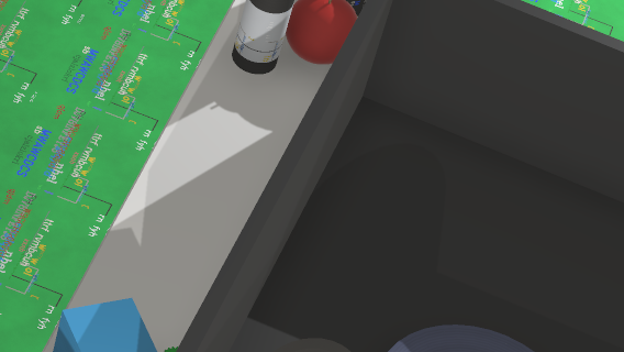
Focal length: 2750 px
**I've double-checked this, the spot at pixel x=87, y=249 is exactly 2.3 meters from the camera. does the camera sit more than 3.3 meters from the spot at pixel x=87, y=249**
nope

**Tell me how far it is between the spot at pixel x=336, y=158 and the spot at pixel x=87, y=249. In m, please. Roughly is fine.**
0.5 meters

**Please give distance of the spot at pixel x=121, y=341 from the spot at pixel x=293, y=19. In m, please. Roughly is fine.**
Straight line: 0.3 meters.

